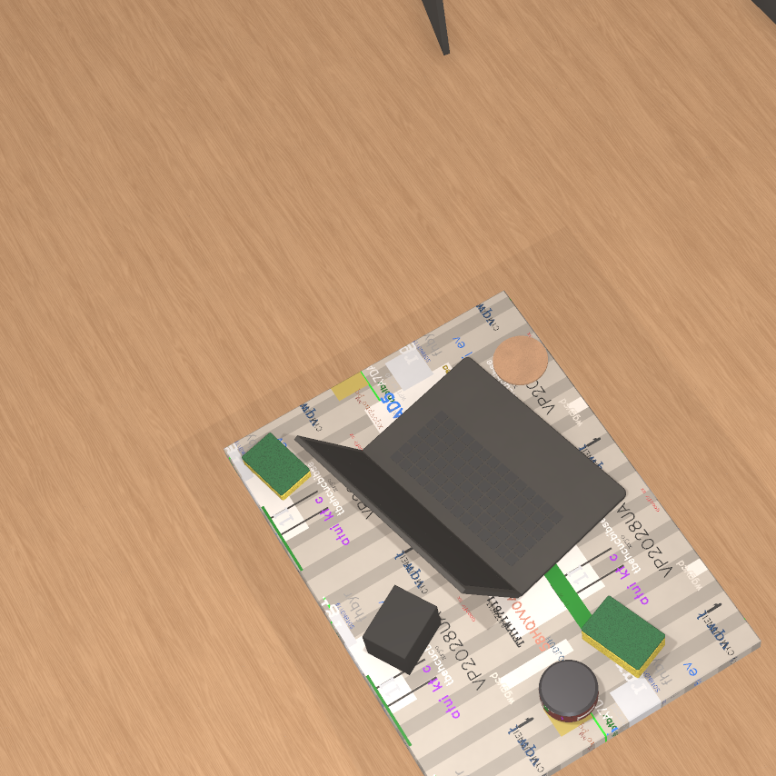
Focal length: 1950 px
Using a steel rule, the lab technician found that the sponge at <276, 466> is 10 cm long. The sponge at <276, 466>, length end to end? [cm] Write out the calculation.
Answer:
Actual size = 10.0 cm (your figure)
So the length is 10.0 cm.
